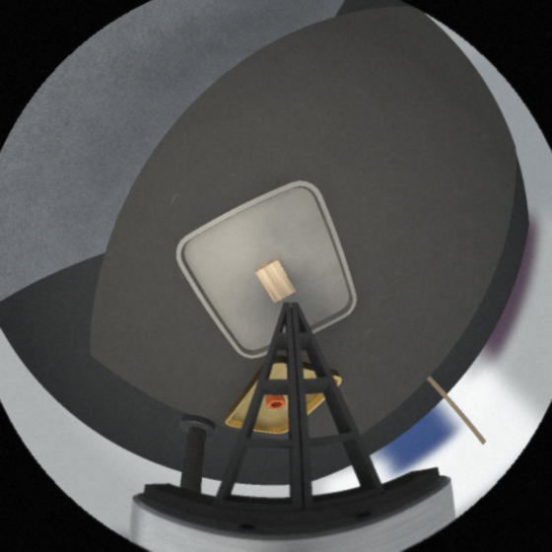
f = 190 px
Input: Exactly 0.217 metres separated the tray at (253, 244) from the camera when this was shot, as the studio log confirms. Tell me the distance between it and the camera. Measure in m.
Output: 0.217 metres
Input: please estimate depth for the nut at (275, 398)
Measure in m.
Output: 0.289 metres
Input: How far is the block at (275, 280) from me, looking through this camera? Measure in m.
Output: 0.217 metres
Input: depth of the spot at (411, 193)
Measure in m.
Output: 0.221 metres
